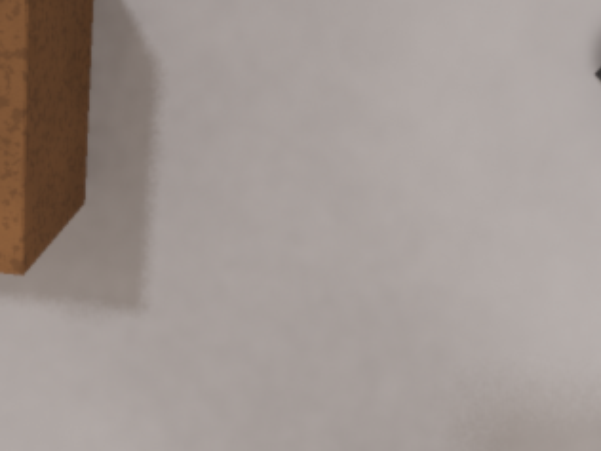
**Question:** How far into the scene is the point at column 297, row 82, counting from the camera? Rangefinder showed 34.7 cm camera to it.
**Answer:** 34.7 cm.

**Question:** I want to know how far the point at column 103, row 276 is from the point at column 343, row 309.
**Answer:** Approx. 11.3 cm.

